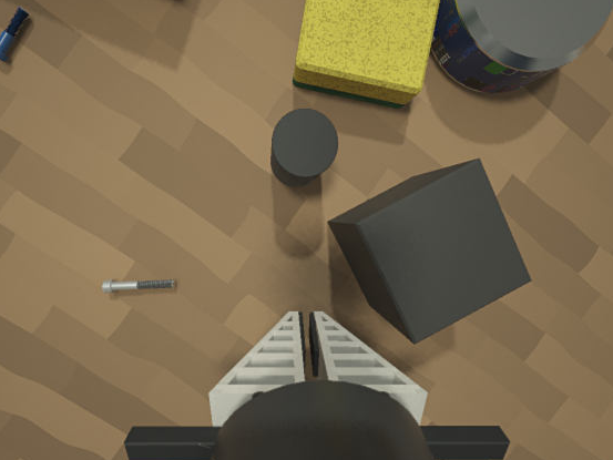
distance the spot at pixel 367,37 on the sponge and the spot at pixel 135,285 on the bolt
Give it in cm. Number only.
17.9
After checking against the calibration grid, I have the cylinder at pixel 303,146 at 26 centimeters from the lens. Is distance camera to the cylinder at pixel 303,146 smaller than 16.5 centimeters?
no
